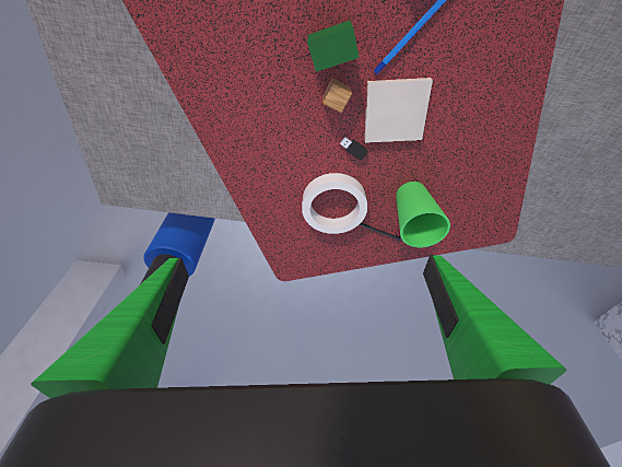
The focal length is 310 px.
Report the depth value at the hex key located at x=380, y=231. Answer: 527 mm
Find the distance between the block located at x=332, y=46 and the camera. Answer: 309 mm
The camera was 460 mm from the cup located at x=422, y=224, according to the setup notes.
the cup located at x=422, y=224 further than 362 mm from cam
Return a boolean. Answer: True
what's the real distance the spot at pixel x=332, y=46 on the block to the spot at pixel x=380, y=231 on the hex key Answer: 305 mm
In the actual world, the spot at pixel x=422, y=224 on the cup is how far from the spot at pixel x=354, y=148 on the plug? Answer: 156 mm
